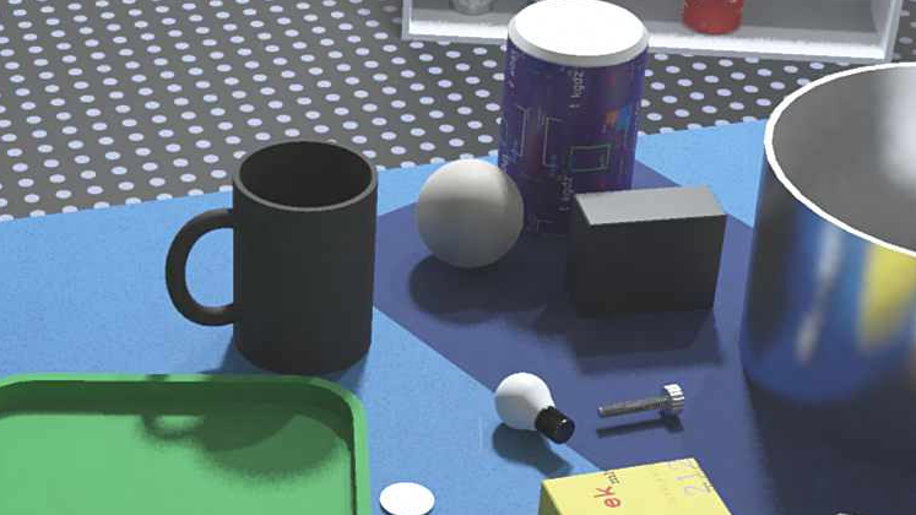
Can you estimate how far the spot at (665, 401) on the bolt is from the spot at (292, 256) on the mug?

0.192 metres

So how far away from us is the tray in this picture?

0.995 metres

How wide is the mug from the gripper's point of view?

0.1 metres

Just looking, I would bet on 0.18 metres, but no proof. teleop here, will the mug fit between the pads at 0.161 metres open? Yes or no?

yes

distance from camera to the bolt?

1.047 metres

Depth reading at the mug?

1.034 metres

